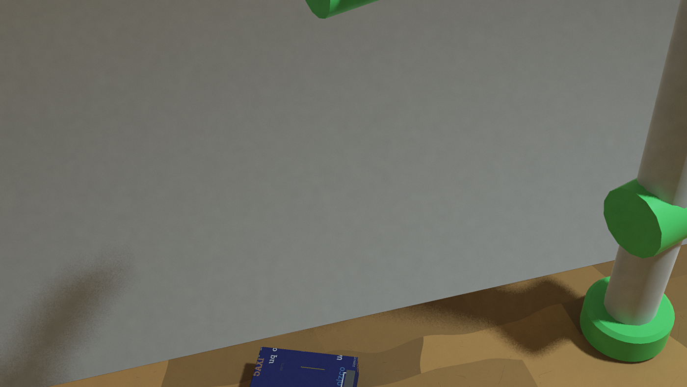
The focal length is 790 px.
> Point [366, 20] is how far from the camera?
272.5 centimetres
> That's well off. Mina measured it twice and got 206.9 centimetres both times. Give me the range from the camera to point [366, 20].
206.9 centimetres
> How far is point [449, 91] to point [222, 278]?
72.3 centimetres
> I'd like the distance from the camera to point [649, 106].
175 centimetres
